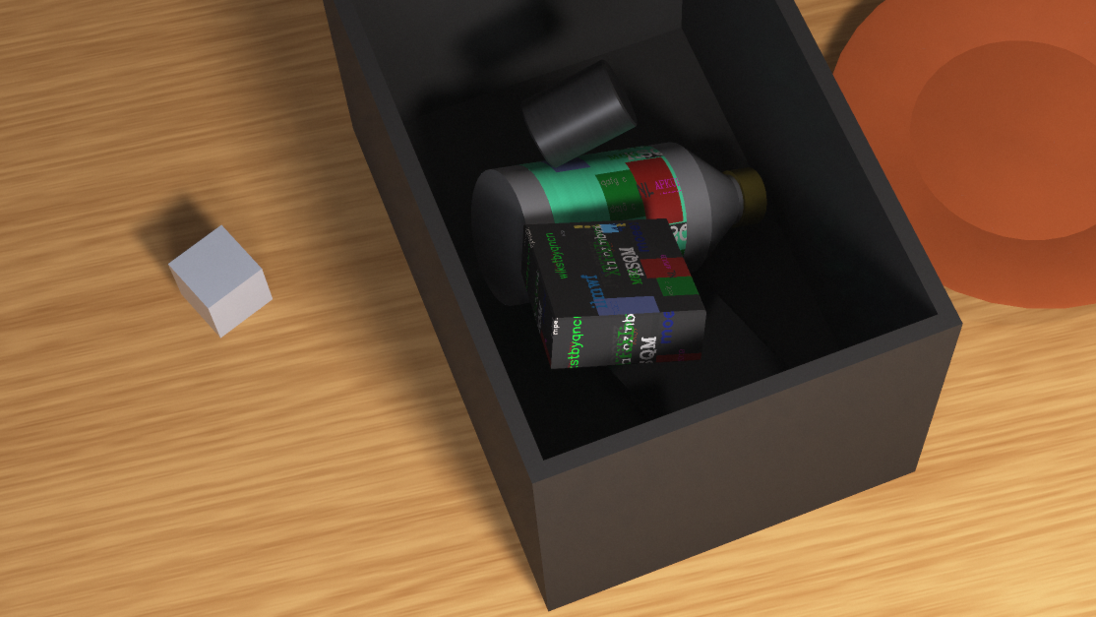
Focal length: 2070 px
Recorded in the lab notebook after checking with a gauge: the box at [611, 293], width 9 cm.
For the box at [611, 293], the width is 9 cm.
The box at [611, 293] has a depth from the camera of 109 cm.
